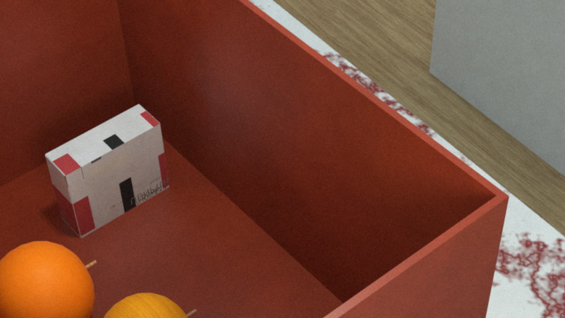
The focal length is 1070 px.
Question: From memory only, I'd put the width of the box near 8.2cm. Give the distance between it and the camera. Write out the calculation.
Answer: Actual span ≈ 9.2 cm
Opposite edges: (56, 199), (162, 142)
Apparent span = sqrt((162 - 56)^2 + (199 - 142)^2) = 120 px
Distance = focal length * actual span / apparent span = 1070 * 9.2 / 120 = 82.0 cm
